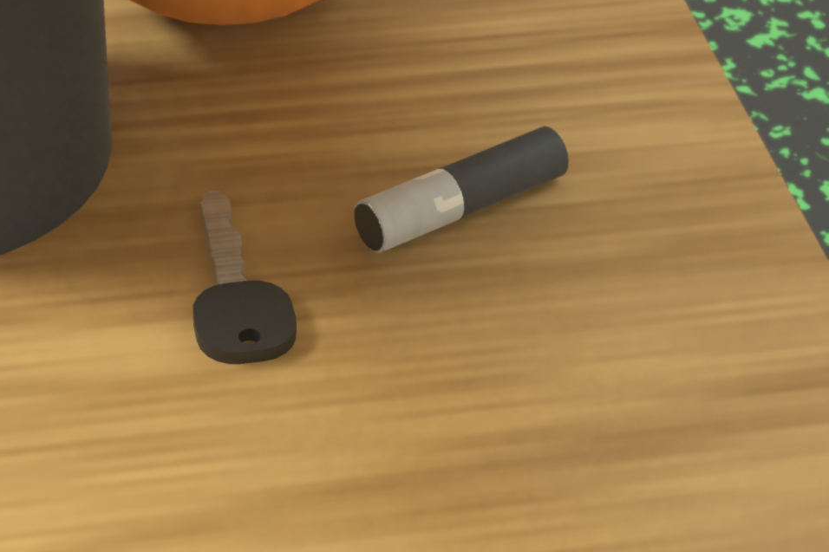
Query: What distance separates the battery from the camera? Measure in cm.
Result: 36.6 cm
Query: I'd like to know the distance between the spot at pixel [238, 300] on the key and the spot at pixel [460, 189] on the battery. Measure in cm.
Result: 4.9 cm
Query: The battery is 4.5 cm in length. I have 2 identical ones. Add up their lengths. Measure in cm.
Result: 9 cm
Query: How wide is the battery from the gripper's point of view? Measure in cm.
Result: 1 cm
